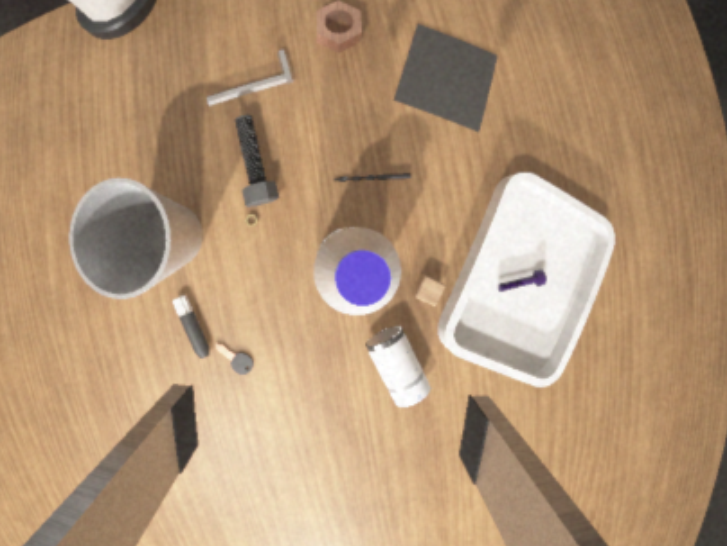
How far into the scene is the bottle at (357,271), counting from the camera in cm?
Somewhere near 22 cm.

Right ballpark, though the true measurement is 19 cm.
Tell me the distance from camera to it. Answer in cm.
You said it's 19 cm.

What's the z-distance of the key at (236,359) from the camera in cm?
29 cm.

